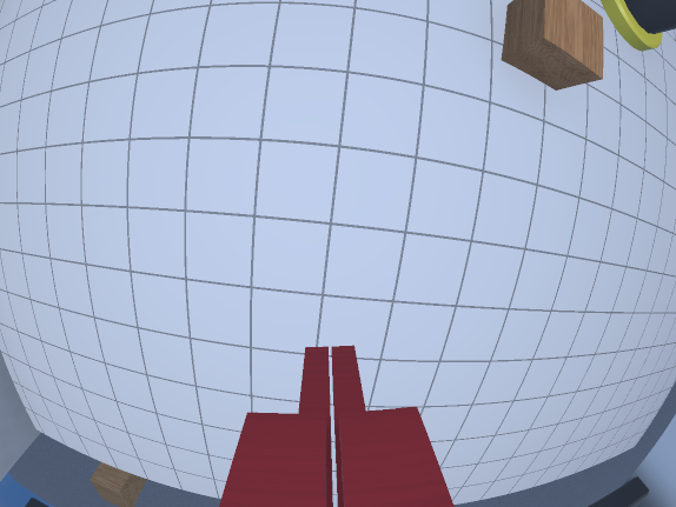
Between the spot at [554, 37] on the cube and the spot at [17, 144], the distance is 0.4 metres.
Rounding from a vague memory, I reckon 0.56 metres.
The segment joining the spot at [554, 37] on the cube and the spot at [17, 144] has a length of 0.4 metres.
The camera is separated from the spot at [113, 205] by 0.18 metres.
